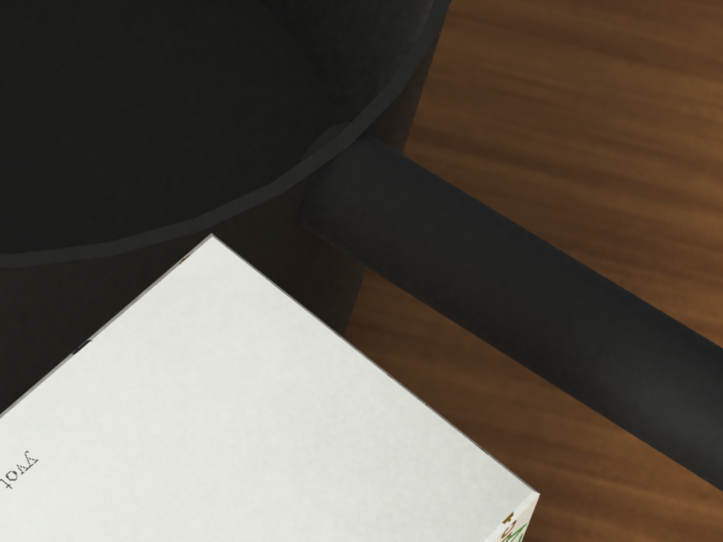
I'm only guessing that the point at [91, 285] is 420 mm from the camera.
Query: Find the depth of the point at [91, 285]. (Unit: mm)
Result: 530 mm
